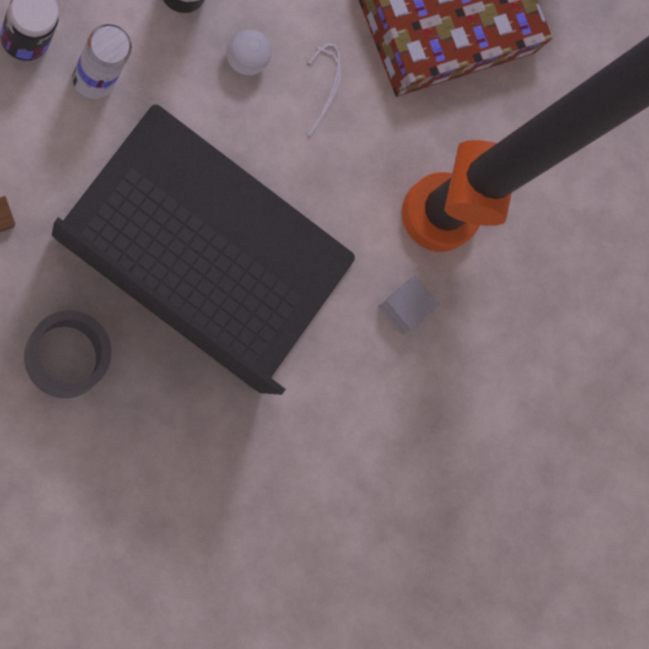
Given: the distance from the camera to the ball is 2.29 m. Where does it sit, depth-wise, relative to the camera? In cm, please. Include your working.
Distance from the camera = 229.0 cm (from the question)
Answer: 229.0 cm
